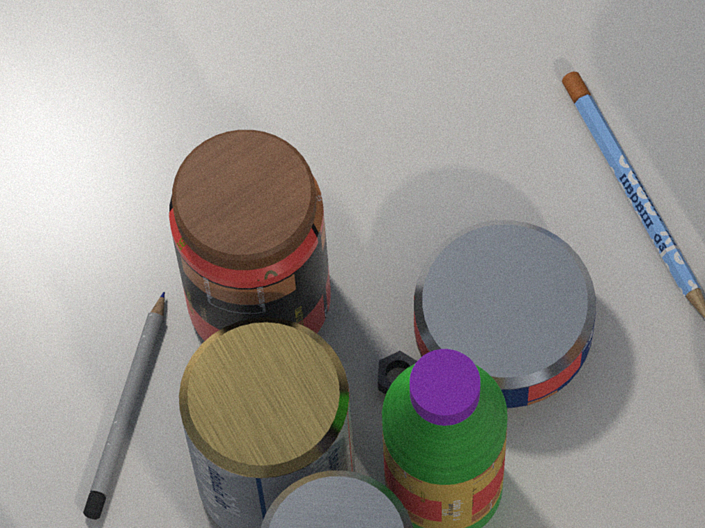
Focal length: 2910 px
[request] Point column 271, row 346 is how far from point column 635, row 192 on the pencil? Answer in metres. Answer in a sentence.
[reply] The straight-line distance between point column 635, row 192 on the pencil and point column 271, row 346 is 0.23 m.
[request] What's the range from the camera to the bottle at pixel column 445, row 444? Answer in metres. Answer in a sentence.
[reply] The camera is separated from the bottle at pixel column 445, row 444 by 1.24 m.
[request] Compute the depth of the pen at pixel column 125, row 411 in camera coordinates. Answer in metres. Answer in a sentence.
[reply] The pen at pixel column 125, row 411 has a depth from the camera of 1.36 m.
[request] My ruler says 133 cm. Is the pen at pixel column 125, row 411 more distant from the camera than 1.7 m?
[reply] nope
